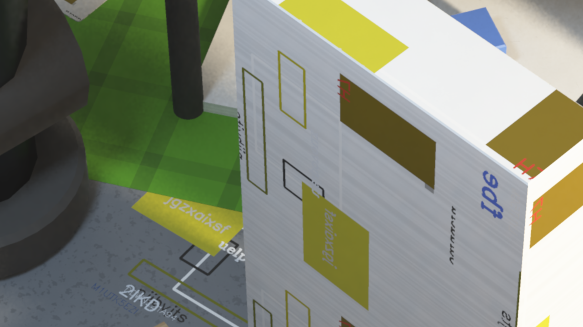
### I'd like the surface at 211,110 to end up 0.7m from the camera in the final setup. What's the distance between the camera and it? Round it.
The surface at 211,110 sits about 1.6m away.

